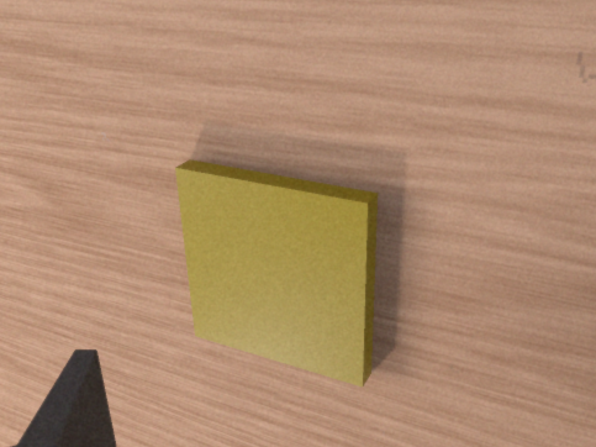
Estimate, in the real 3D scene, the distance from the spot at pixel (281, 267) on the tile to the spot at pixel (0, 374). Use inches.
~5.5 inches
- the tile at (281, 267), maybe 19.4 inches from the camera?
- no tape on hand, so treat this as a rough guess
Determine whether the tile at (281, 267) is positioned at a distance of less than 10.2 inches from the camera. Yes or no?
yes
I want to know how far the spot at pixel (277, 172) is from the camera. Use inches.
~5.6 inches
